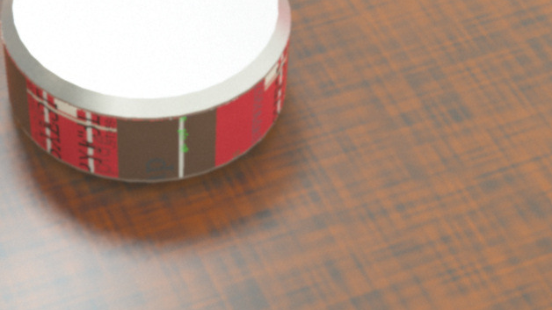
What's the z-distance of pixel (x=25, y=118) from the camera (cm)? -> 48.9
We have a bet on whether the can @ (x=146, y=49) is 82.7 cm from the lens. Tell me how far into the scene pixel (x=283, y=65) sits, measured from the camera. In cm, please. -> 49.1
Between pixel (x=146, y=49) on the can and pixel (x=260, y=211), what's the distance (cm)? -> 5.7
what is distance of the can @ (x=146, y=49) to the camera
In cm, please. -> 47.7
